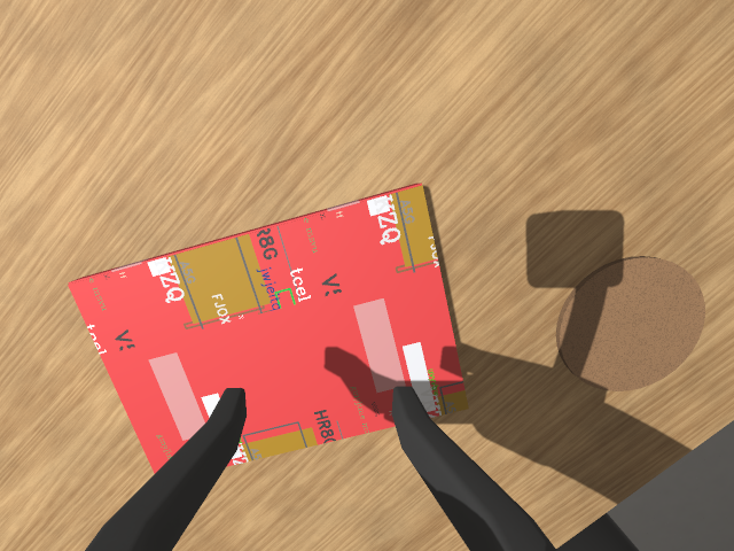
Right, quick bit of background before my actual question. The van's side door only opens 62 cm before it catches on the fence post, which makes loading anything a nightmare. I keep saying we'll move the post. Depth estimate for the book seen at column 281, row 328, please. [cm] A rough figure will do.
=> 22 cm
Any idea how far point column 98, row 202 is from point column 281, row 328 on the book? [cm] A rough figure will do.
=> 13 cm
